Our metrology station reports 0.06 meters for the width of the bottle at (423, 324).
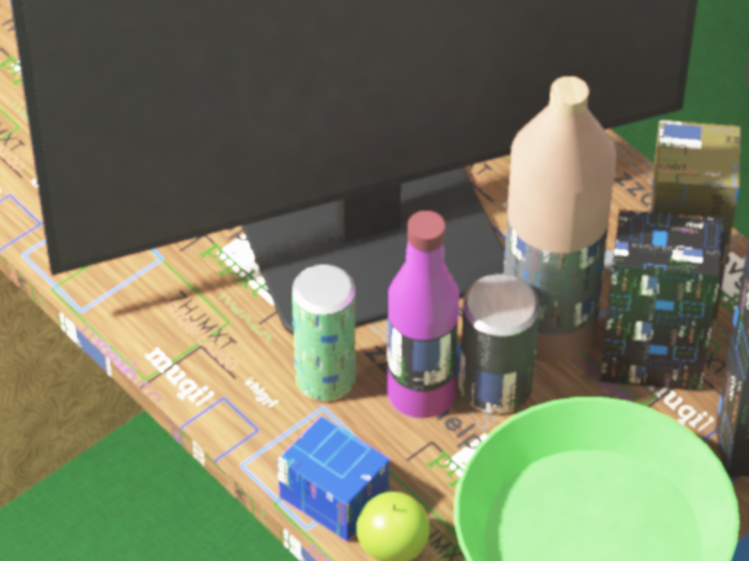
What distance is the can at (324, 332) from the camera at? around 2.33 meters
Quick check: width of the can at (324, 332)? around 0.05 meters
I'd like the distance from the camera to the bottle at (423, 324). around 2.3 meters
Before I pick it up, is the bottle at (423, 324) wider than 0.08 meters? no
